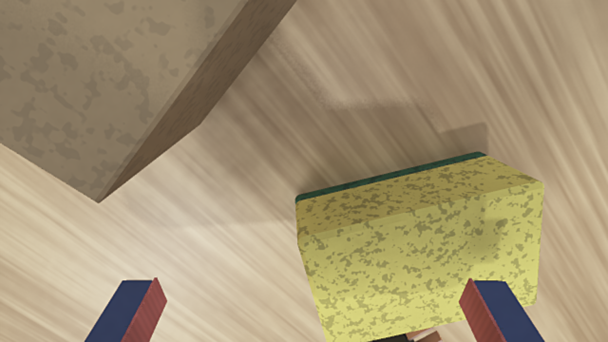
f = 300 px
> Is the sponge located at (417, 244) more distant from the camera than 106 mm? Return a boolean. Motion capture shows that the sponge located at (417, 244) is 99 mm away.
false
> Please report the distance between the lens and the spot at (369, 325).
about 111 mm
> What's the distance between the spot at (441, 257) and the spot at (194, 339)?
about 132 mm
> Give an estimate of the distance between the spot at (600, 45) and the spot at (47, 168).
about 175 mm
